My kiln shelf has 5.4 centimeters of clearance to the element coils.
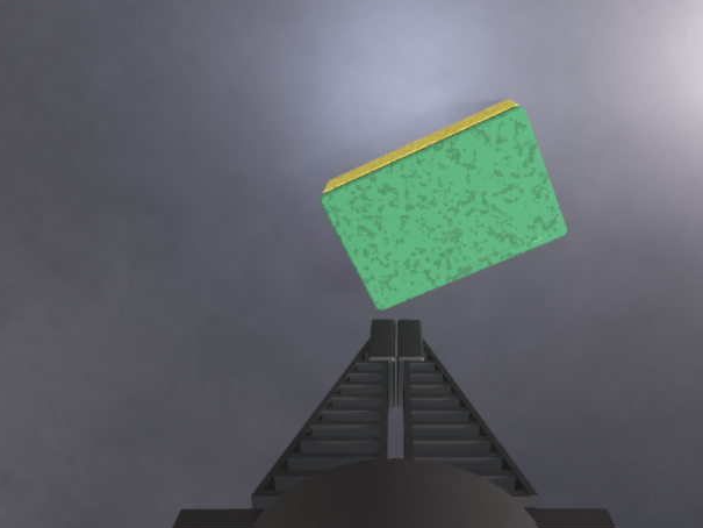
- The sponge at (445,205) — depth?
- 25 centimeters.
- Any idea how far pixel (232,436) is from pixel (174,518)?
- 8.4 centimeters.
